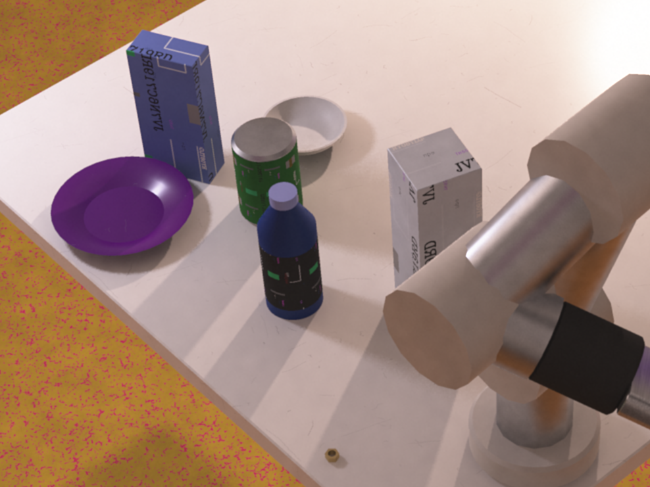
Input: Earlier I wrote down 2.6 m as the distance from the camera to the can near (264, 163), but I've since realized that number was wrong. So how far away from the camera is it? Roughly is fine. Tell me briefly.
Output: Around 2.1 m.
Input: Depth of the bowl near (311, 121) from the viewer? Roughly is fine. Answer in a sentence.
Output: It's roughly 2.3 m from the lens.
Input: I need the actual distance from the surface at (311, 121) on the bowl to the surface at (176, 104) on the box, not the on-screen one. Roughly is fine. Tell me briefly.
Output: Around 0.2 m, point to point.
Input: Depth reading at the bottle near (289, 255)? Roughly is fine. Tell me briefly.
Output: About 2 m from the camera.
